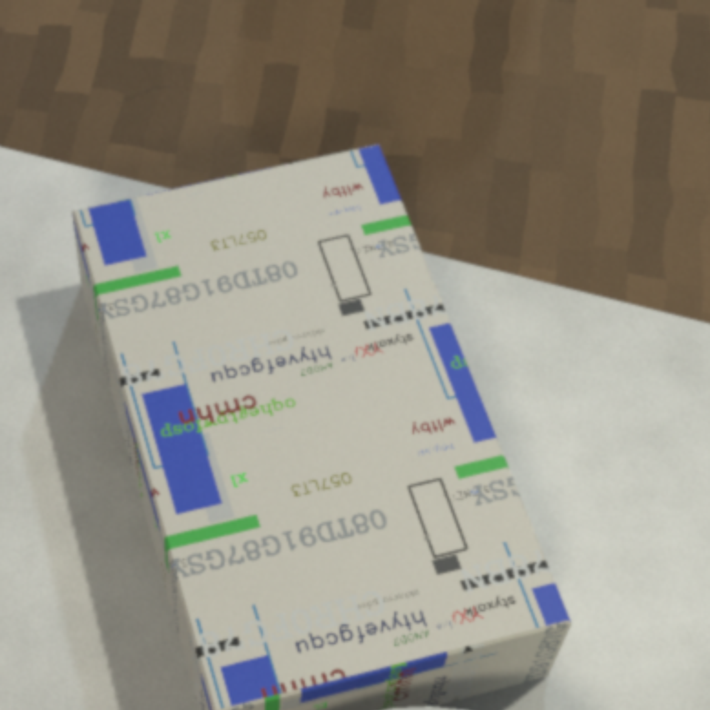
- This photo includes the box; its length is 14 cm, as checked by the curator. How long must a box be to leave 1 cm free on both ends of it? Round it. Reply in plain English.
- That would be 16 cm.
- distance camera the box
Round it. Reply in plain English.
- That's 39 cm.
